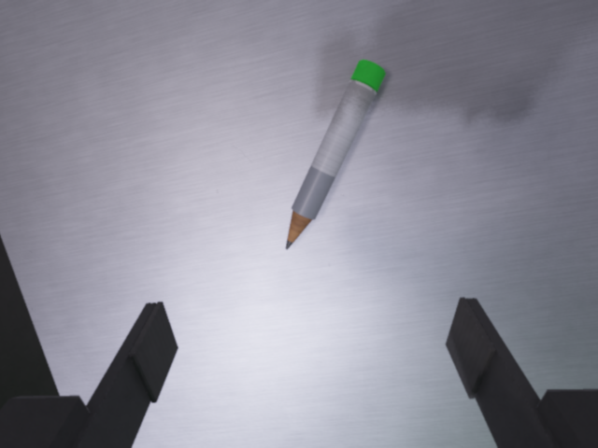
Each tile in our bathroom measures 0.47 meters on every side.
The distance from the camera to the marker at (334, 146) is 0.19 meters.
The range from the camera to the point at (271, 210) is 0.22 meters.
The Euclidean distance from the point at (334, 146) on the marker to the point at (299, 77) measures 0.05 meters.
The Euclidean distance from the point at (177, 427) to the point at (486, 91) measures 0.34 meters.
